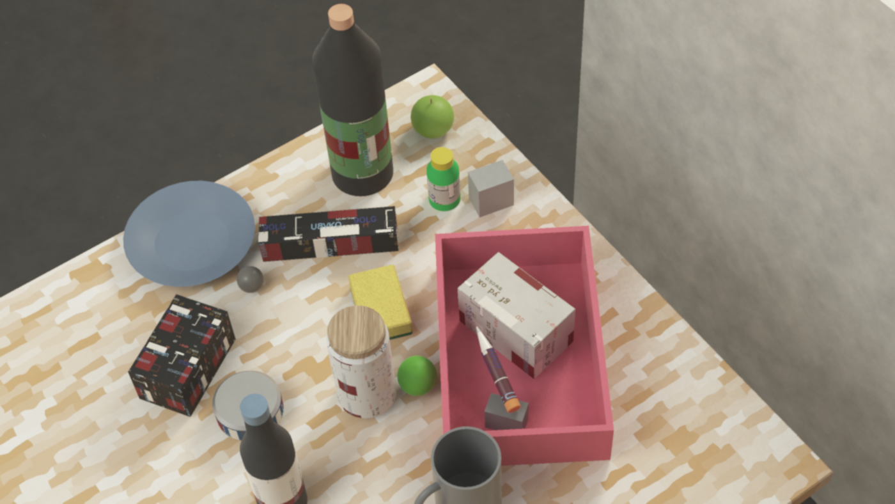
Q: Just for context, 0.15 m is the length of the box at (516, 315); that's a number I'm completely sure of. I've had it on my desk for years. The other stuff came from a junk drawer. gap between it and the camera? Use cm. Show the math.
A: True size ≈ 15.0 cm (from the question)
Endpoints: (469, 277), (563, 350)
Apparent size = √((563 − 469)² + (350 − 277)²) = 119 px
Focal length ≈ 1400 px
Depth = focal length × true size / apparent size = 1400 × 15.0 / 119 = 176.5 cm
